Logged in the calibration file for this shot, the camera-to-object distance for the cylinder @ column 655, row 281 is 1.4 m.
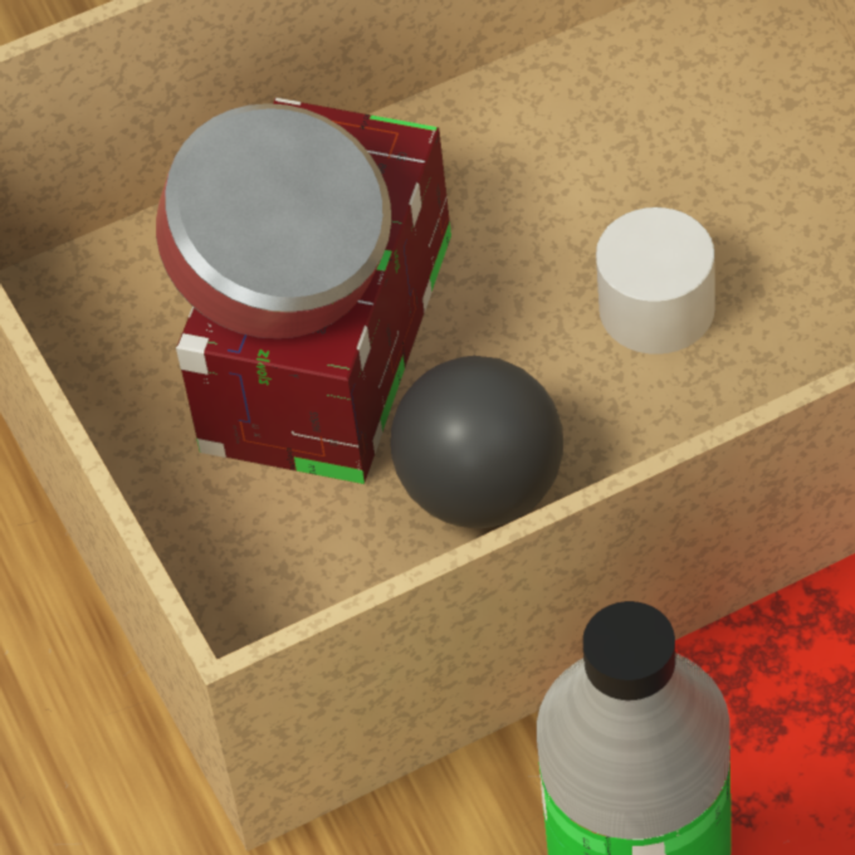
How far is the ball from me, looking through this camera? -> 1.3 m
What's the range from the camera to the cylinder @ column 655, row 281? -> 1.4 m
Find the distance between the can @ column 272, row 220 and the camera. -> 1.3 m
